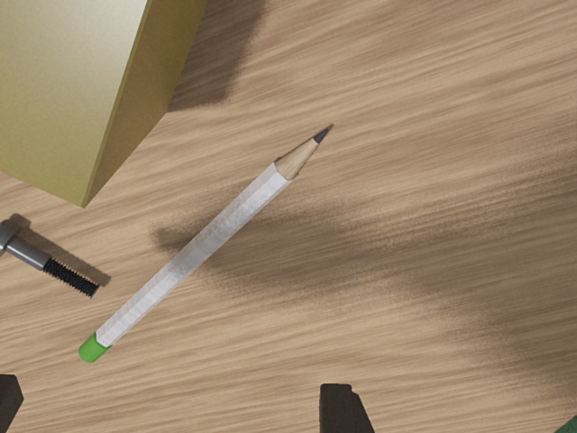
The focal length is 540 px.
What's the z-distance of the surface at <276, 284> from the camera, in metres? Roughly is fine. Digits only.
0.17
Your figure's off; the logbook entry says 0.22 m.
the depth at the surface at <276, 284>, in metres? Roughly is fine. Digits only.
0.22
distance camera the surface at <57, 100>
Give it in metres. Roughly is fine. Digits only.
0.11
